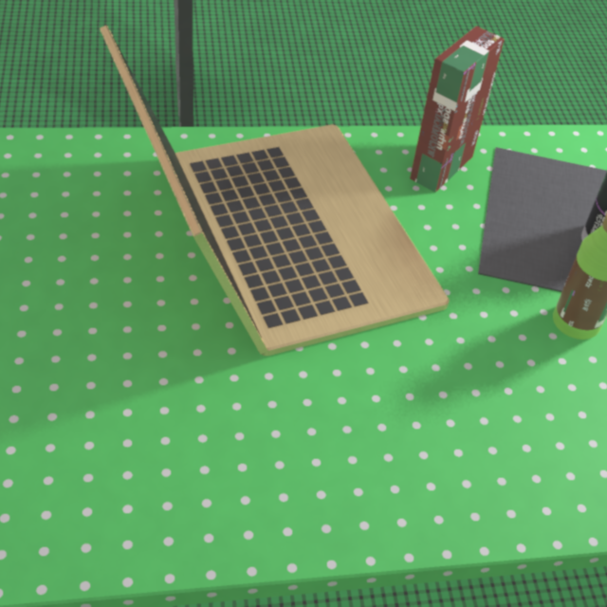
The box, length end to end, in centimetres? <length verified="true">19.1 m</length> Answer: About 19.1cm, going by the photo. Is 19.1 m a typo?
